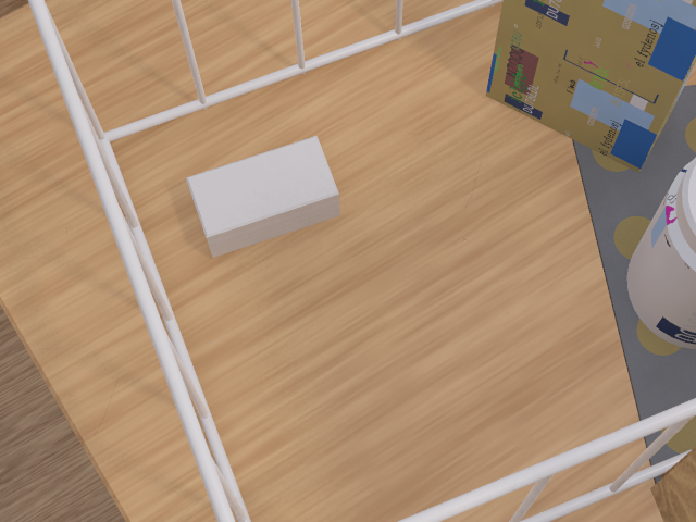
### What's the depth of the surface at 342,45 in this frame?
approximately 652 millimeters

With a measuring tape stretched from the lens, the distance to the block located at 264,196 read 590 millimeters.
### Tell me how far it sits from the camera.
590 millimeters

